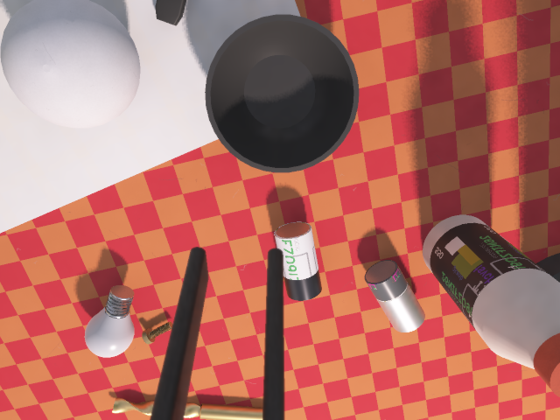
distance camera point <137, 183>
Approx. 29.1 centimeters
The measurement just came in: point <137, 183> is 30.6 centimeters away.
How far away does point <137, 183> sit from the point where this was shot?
30.6 centimeters
